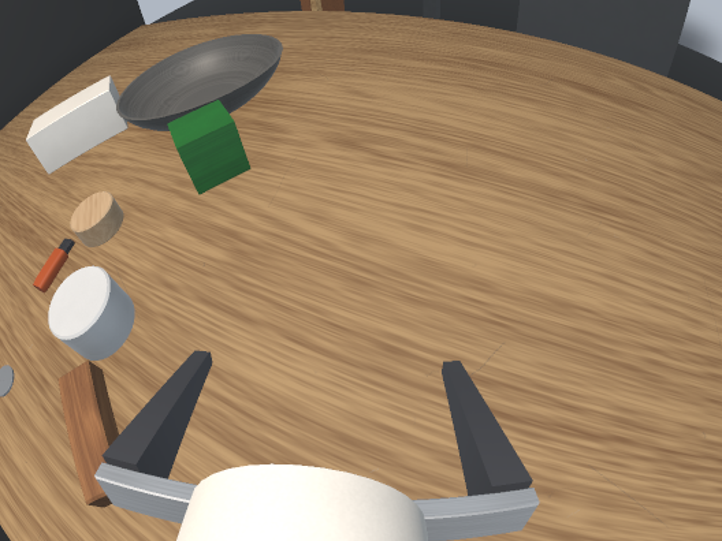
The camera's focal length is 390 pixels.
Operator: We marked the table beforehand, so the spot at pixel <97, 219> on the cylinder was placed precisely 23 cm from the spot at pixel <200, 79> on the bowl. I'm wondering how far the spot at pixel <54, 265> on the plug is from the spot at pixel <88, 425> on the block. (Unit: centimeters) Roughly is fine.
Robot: 15 cm.
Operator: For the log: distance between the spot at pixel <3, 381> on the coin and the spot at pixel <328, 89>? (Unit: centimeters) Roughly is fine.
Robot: 38 cm.
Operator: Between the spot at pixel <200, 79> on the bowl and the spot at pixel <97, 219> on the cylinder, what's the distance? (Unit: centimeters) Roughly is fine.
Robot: 23 cm.
